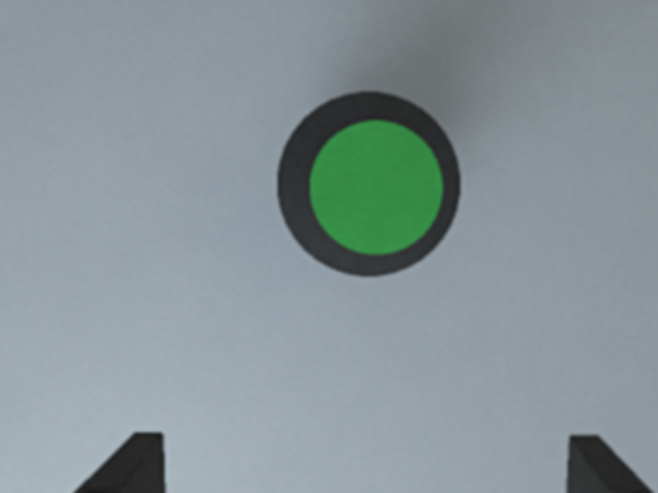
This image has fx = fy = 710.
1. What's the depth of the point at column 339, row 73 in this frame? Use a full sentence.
The point at column 339, row 73 has a depth from the camera of 288 millimetres.
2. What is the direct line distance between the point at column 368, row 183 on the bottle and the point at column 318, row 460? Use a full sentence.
The vector from the point at column 368, row 183 on the bottle to the point at column 318, row 460 has a length of 180 millimetres.
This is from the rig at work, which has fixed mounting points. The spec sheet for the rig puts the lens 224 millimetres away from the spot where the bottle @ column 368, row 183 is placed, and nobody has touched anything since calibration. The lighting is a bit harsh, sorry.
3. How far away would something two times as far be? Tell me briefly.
That would be 448 millimetres.
